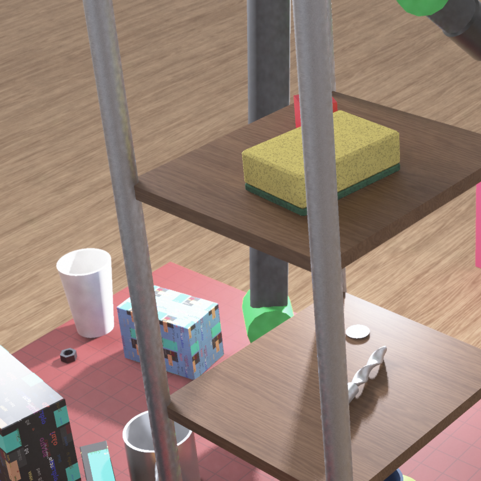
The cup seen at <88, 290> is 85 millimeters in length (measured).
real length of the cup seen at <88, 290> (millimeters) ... 85
